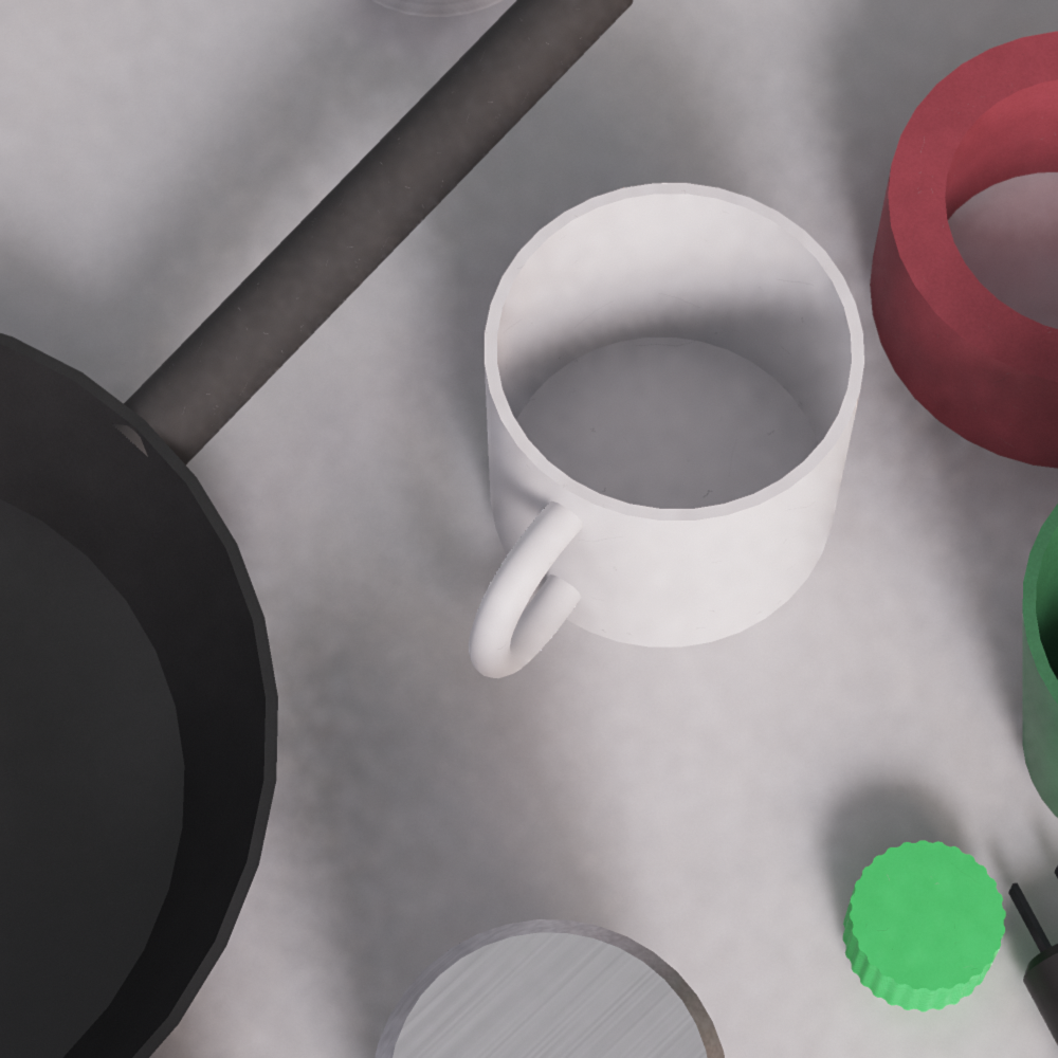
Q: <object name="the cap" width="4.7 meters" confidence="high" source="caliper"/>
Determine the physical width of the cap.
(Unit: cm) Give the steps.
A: 4.7 meters can't be right, so I'll go by the picture.
Distance: about 71.9 cm
Endpoints: (850, 903), (997, 949)
Apparent size = sqrt((997 - 850)^2 + (949 - 903)^2) = 154 px
Focal length: about 3000 px
Real size = distance * apparent size / focal length = 71.9 * 154 / 3000 = 3.7 cm
